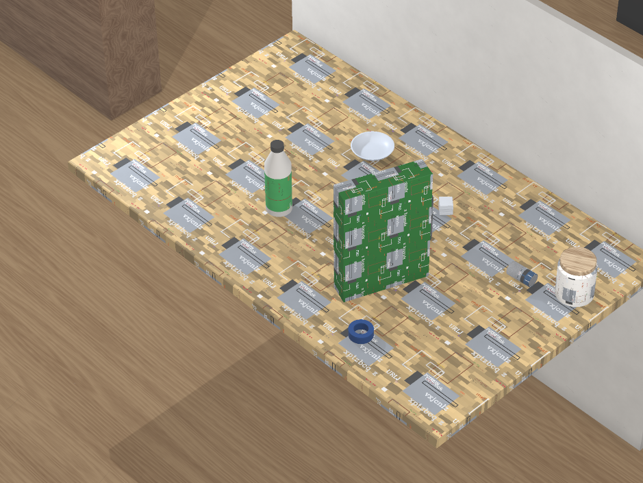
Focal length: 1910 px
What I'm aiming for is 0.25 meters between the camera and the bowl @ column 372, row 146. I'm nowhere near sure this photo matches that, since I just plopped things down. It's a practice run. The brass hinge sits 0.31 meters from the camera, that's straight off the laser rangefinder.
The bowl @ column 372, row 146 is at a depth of 4.47 meters.
